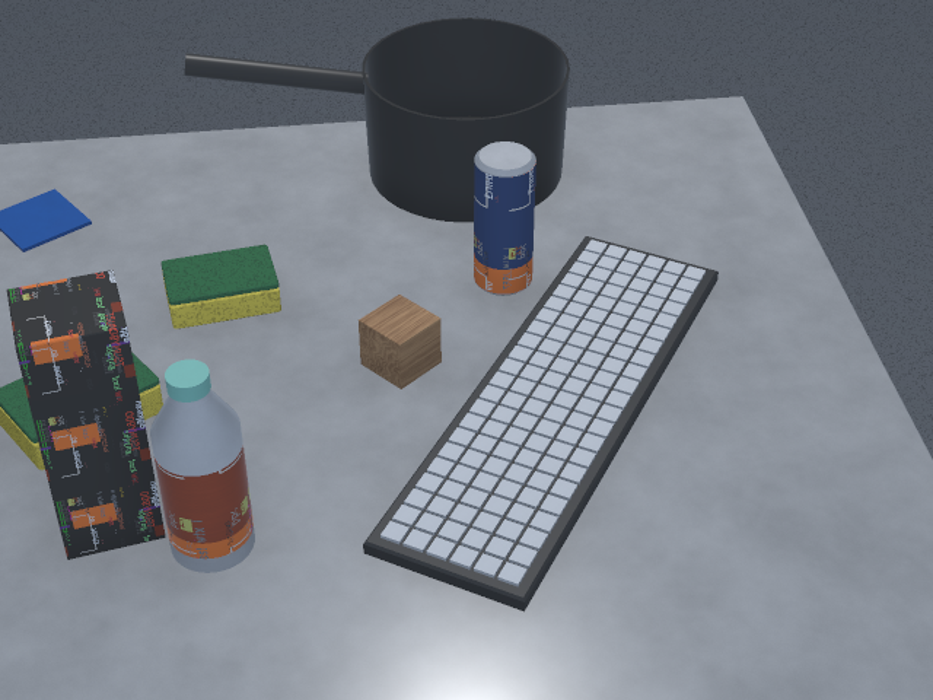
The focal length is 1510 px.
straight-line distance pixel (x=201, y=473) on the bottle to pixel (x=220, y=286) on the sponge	31cm.
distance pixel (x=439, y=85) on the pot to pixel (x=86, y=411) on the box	66cm.
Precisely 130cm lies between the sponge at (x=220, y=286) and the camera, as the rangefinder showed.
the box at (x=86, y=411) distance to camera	102cm.
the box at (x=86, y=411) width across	7cm.
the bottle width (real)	6cm.
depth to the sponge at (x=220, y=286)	130cm.
